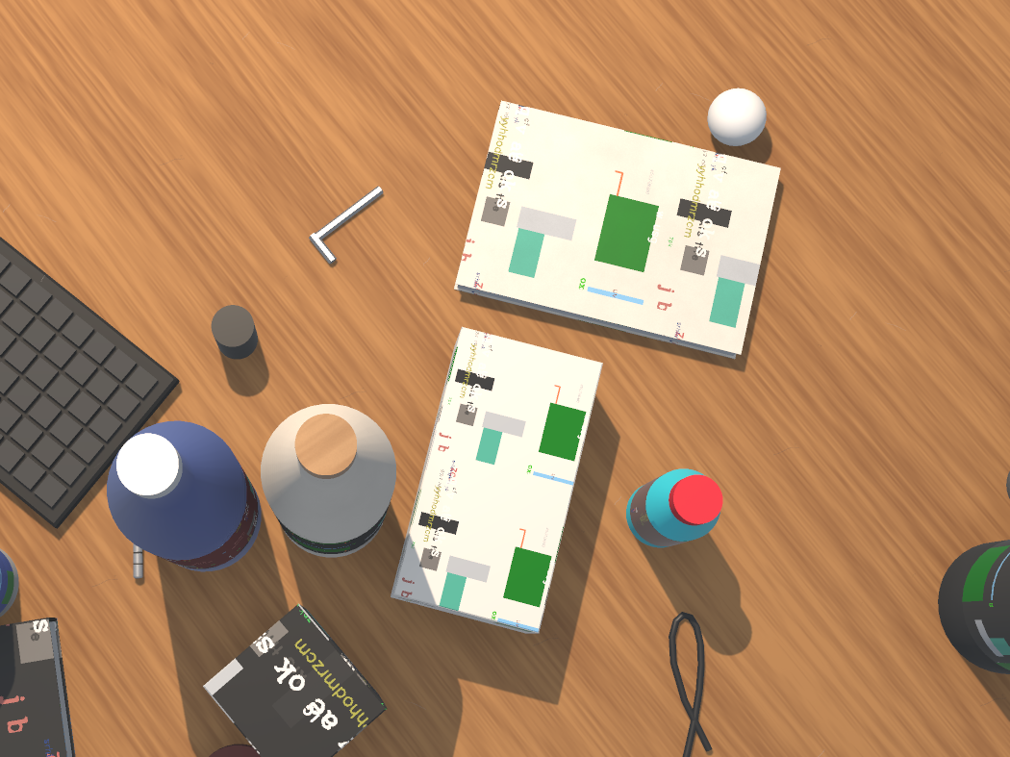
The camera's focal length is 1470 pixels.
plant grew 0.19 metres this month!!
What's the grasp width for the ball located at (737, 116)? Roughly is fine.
Somewhere near 0.04 metres.
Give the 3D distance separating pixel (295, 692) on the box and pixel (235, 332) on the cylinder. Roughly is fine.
That's roughly 0.28 metres.
